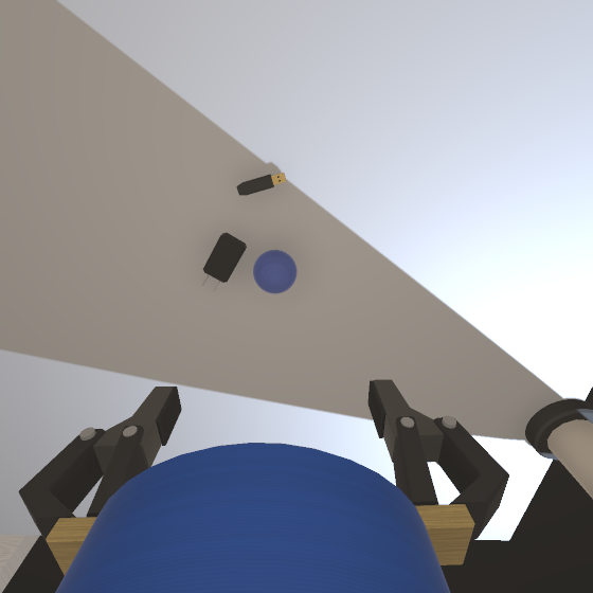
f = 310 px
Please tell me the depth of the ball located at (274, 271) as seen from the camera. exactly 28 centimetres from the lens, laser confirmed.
28 centimetres from the camera.
